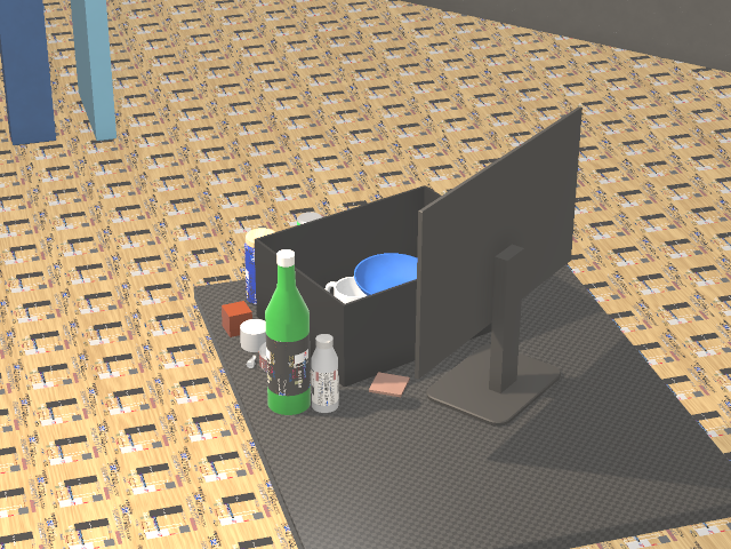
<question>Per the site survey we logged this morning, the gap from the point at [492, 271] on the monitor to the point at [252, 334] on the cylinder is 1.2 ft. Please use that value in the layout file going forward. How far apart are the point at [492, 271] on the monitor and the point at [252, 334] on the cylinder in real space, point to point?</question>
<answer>From what you told me, 1.2 ft.</answer>
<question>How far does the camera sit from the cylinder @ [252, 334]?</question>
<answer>It's 7.4 ft away.</answer>
